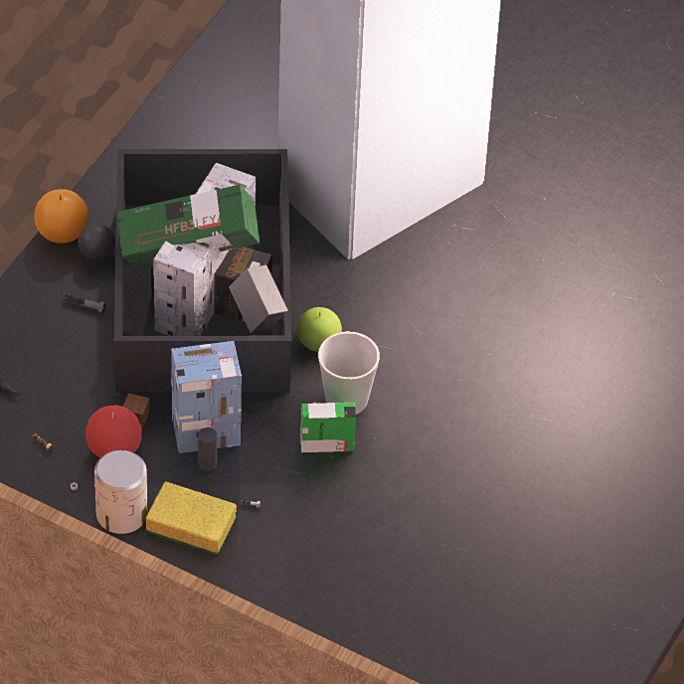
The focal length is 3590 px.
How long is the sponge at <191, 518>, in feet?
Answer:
About 0.4 ft.
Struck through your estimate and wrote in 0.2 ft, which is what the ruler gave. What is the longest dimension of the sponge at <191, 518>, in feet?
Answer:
0.2 ft.
